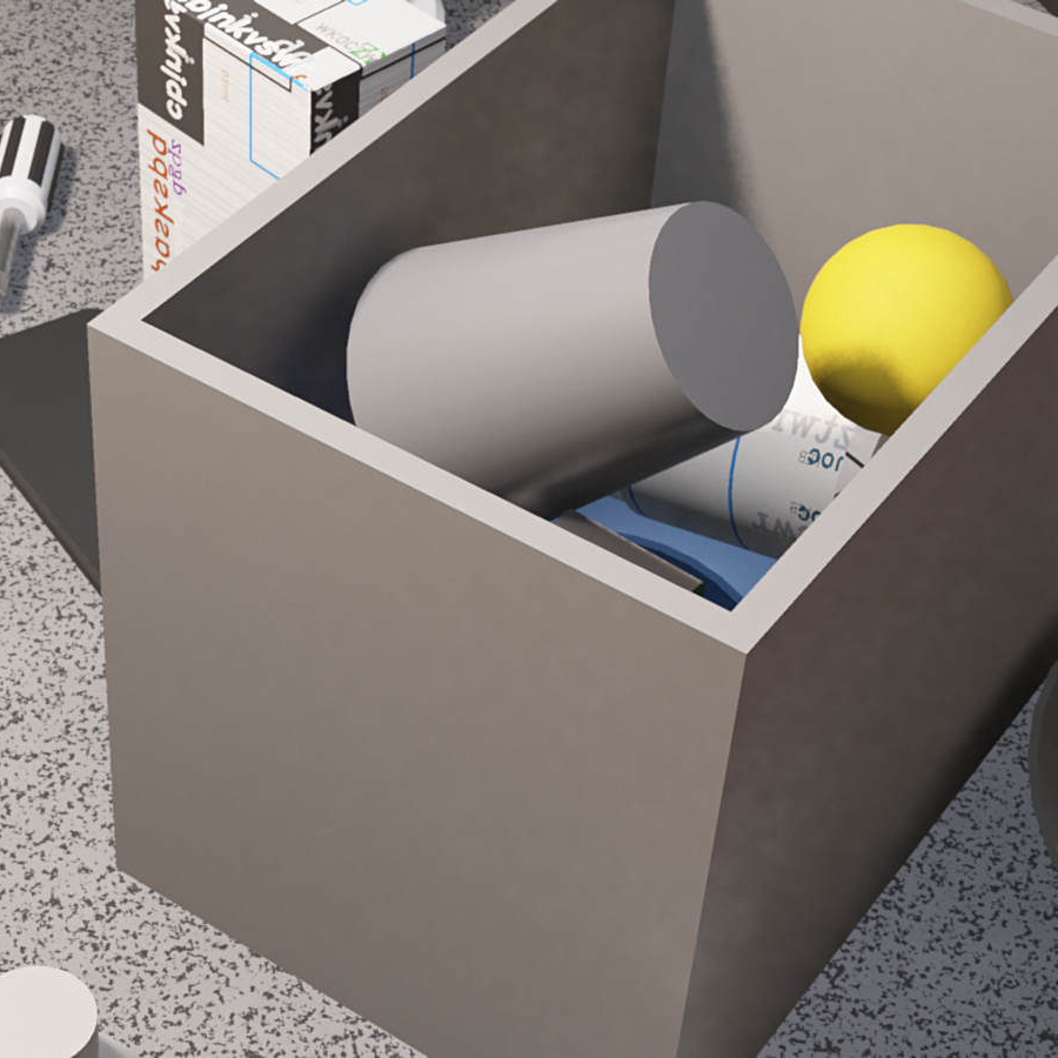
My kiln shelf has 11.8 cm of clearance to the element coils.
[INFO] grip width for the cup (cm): 7.8
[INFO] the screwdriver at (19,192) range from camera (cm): 108.8
